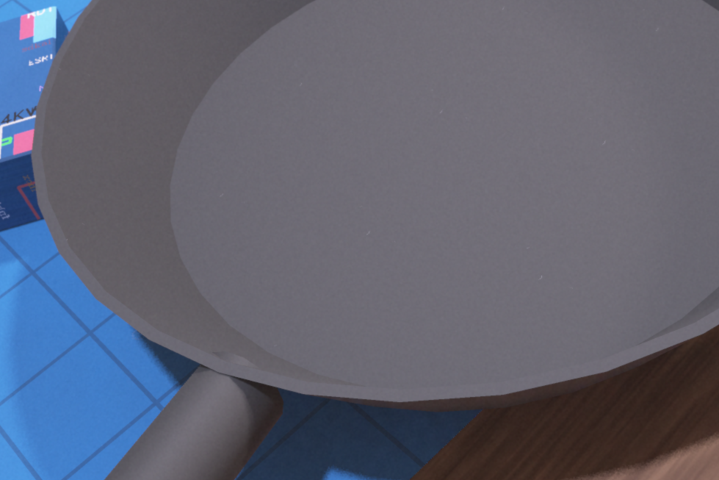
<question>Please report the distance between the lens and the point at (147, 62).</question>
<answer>337 mm.</answer>
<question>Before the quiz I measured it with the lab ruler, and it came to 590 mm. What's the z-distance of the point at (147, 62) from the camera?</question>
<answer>590 mm.</answer>
